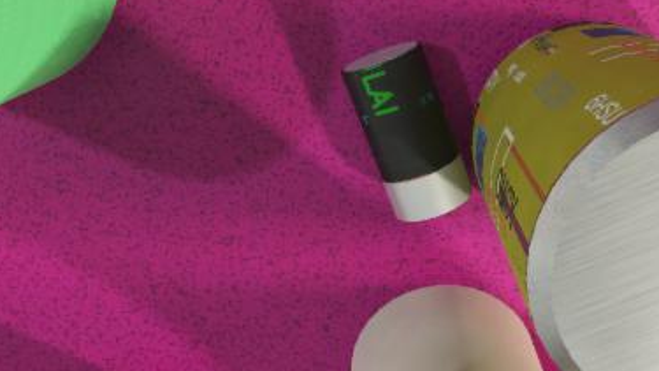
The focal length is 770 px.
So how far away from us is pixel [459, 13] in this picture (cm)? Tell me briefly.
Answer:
Pixel [459, 13] sits about 23.8 centimeters away.
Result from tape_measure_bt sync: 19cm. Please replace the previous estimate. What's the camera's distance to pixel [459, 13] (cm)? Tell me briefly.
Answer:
19 centimeters from the camera.
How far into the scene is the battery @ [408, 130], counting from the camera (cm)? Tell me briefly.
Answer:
The depth is 17.9 centimeters.
